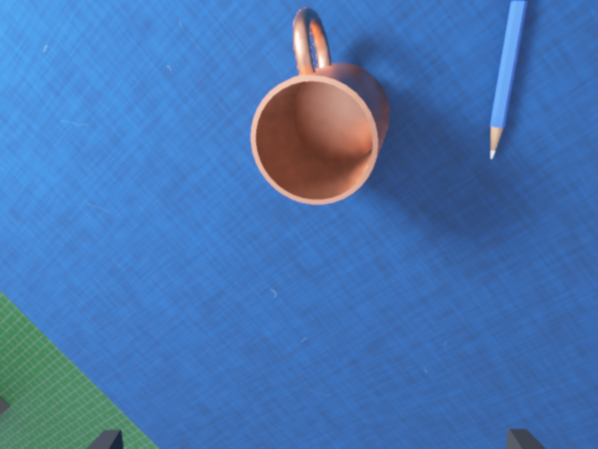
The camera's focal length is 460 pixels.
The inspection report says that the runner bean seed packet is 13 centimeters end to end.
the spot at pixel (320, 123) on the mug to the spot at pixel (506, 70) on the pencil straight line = 13.3 centimeters
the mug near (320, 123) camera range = 35.3 centimeters
